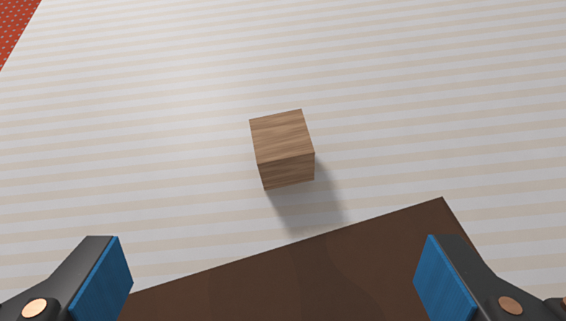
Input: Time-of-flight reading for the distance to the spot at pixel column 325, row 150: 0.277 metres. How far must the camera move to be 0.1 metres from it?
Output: Going by the figure you gave, it's 0.177 metres.
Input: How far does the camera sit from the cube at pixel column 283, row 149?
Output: The camera is 0.228 metres from the cube at pixel column 283, row 149.
